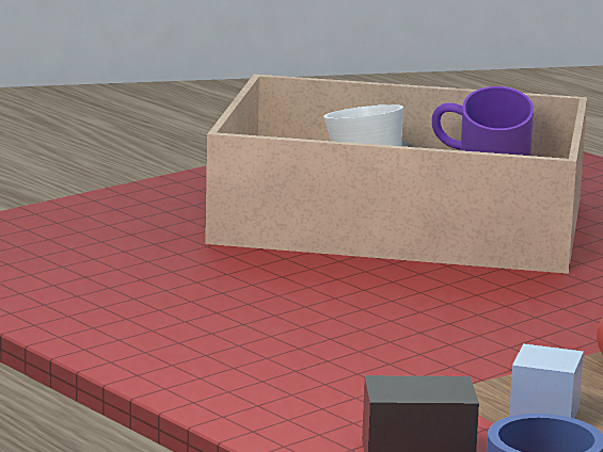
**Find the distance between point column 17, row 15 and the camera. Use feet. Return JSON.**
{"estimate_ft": 17.2}

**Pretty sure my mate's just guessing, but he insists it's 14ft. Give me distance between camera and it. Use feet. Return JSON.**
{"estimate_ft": 17.2}

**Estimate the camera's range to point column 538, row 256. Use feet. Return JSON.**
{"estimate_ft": 7.4}

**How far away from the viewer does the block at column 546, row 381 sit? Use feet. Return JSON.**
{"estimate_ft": 6.1}

